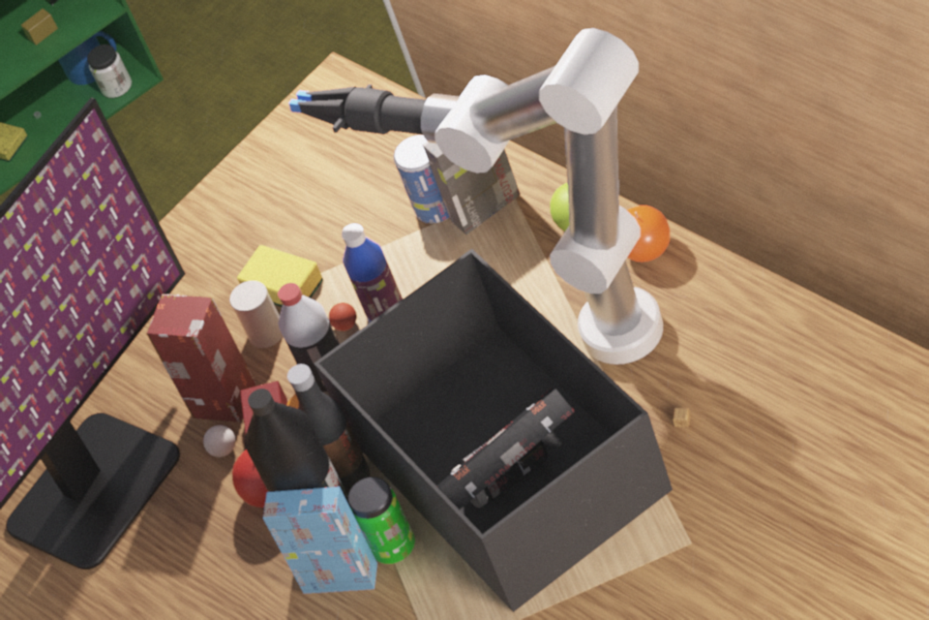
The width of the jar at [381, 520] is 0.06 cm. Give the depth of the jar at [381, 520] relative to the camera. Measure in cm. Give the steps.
0.06 cm can't be right, so I'll go by the picture.
Physical size ≈ 5.9 cm
Endpoints: (360, 530), (402, 509)
Size in the image = √((402 - 360)² + (530 - 509)²) = 47 px
Focal length ≈ 2600 px
Depth = focal length · physical size / size in the image = 2600 · 5.9 / 47 = 326.4 cm
